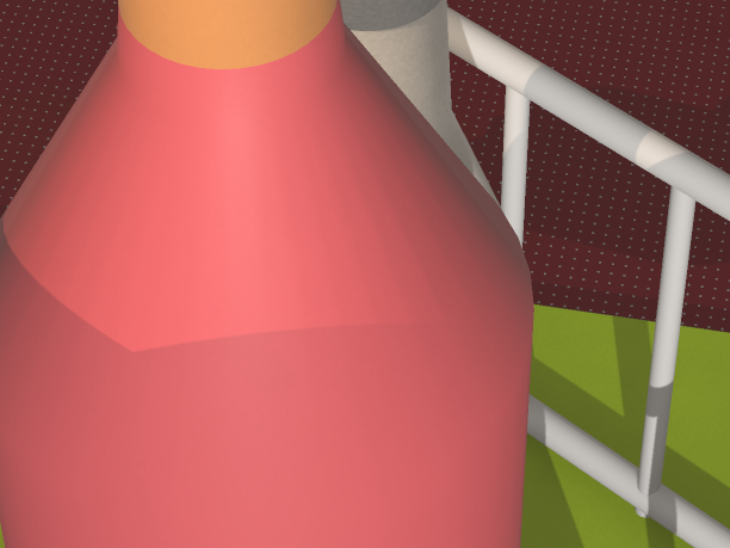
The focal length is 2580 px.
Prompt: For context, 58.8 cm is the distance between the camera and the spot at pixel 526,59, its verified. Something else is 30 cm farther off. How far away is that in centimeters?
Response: 88.8 cm

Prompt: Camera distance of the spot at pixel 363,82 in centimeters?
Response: 36 cm

